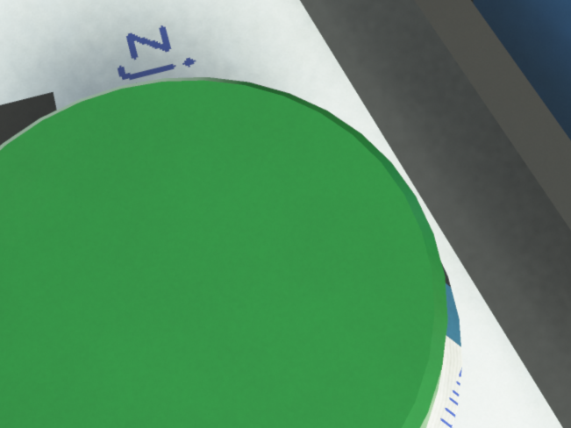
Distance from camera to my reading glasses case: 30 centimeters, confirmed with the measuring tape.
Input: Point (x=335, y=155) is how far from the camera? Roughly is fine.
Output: ~16 centimeters
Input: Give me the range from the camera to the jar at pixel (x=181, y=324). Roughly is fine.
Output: ~15 centimeters
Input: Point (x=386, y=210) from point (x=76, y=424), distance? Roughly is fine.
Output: ~5 centimeters
